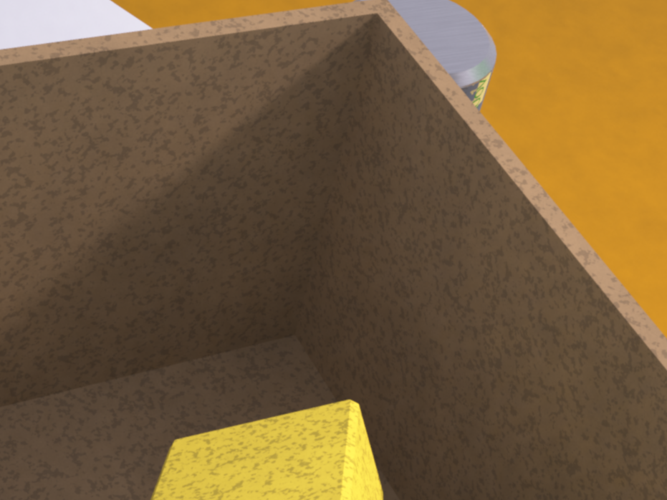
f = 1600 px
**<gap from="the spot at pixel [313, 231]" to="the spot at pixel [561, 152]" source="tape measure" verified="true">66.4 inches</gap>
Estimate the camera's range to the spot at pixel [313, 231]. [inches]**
That's 25 inches.

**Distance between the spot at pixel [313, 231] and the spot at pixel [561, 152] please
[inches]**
66.4 inches, going by the figure you gave.

